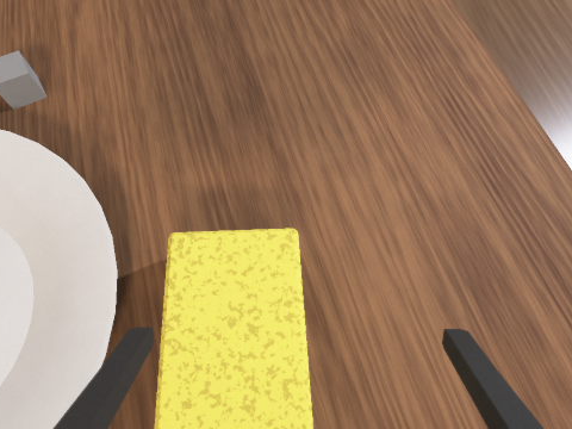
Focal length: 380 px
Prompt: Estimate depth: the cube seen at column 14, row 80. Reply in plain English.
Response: Roughly 204 mm.

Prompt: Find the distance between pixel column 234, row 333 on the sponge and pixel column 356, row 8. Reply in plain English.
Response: Looks like 238 mm.

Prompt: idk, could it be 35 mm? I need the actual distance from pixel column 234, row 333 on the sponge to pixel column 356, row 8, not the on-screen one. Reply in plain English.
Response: Straight line: 238 mm.

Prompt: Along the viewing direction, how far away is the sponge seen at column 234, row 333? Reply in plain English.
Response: About 147 mm from the camera.

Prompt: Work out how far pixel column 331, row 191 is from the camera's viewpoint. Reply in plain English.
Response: Somewhere near 205 mm.

